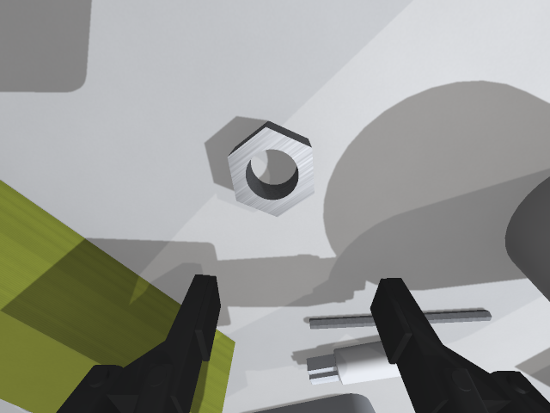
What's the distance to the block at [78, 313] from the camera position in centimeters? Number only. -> 8.9
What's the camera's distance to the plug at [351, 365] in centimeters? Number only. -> 12.2
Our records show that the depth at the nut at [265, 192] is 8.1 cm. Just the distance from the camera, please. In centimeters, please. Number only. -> 8.1
